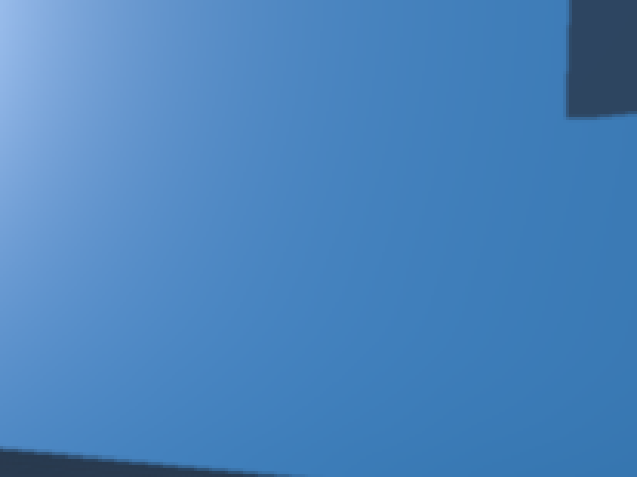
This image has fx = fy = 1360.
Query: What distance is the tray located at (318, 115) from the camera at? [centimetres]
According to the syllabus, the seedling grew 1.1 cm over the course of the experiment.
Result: 29.2
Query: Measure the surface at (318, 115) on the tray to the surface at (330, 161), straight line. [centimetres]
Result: 1
